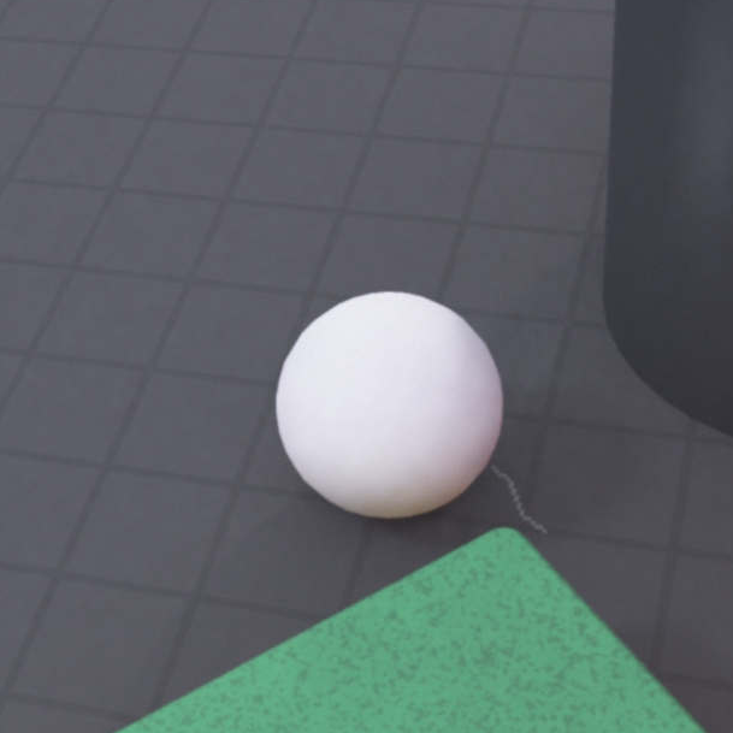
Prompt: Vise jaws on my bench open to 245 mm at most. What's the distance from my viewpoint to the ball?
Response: 283 mm

